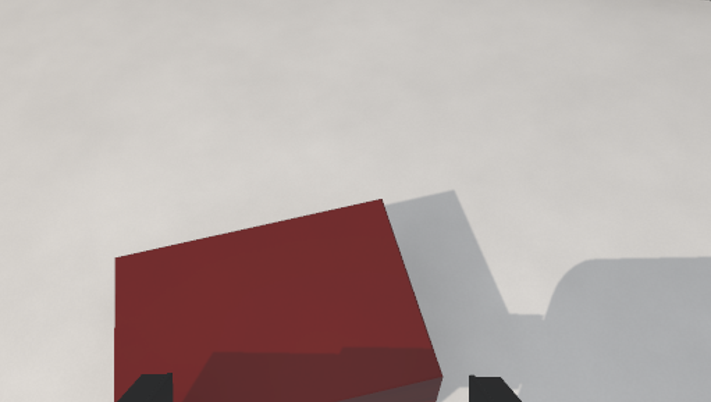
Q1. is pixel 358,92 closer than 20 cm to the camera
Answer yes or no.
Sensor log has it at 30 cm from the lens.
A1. No.

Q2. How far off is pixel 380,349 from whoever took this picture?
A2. 18.3 cm.

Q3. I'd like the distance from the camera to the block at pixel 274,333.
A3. 18.7 cm.

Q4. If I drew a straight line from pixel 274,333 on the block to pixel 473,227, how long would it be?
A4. 10.5 cm.

